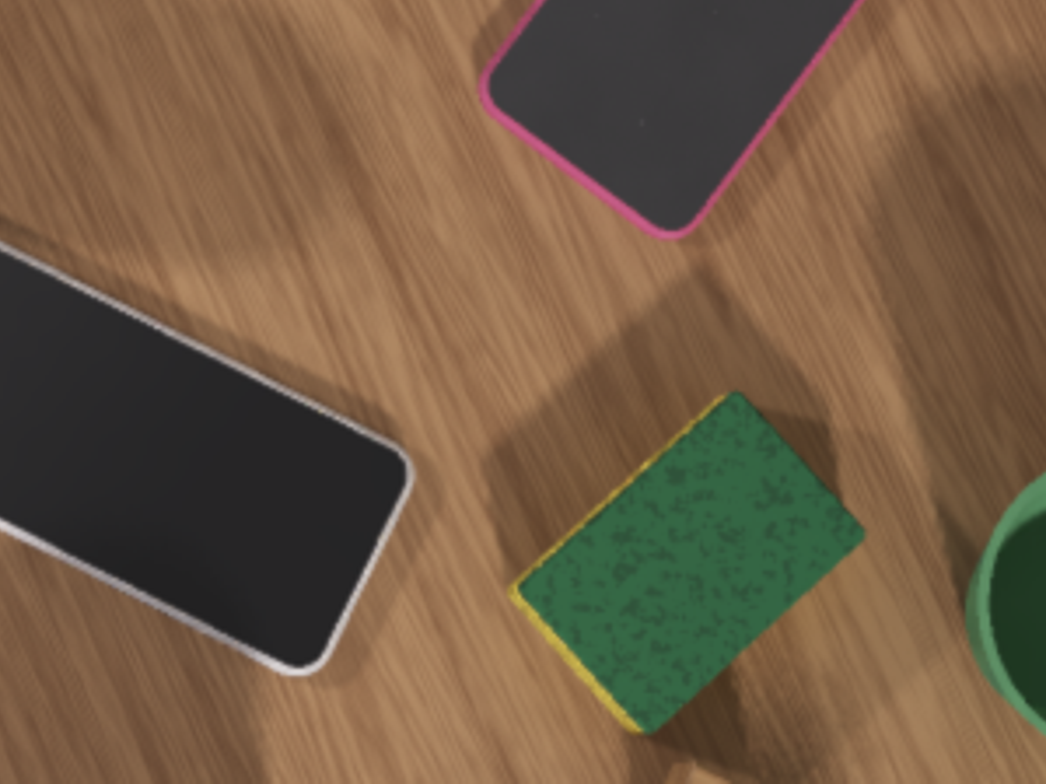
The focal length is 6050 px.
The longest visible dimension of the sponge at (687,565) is 0.09 m.
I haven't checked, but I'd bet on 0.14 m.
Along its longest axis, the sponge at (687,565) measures 0.09 m.
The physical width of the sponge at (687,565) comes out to 0.06 m.
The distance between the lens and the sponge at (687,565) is 1.71 m.
